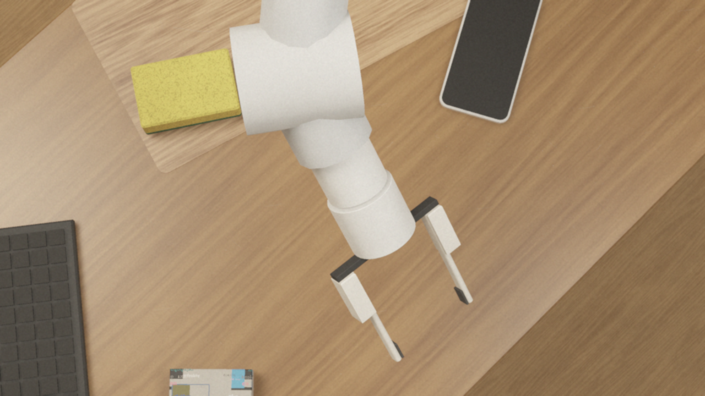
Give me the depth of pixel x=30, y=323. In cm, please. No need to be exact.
Pixel x=30, y=323 sits 128 centimeters from the camera.
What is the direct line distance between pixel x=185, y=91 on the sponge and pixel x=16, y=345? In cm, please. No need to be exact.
The segment joining pixel x=185, y=91 on the sponge and pixel x=16, y=345 has a length of 31 centimeters.
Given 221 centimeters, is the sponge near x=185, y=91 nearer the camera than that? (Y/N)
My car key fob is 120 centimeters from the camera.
Y.
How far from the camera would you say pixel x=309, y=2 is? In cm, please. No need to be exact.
The distance from the camera to pixel x=309, y=2 is 93 centimeters.
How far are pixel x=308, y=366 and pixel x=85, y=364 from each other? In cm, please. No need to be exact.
The vector from pixel x=308, y=366 to pixel x=85, y=364 has a length of 23 centimeters.
